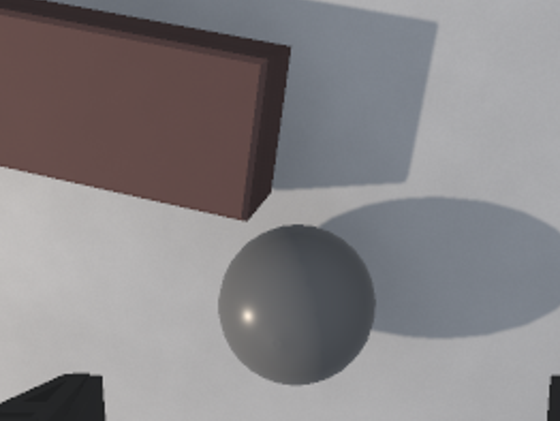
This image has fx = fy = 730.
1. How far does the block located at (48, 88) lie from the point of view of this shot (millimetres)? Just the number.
194
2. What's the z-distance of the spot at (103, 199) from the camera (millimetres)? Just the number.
233
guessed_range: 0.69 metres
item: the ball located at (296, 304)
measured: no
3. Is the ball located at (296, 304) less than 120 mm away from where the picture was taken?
Nope
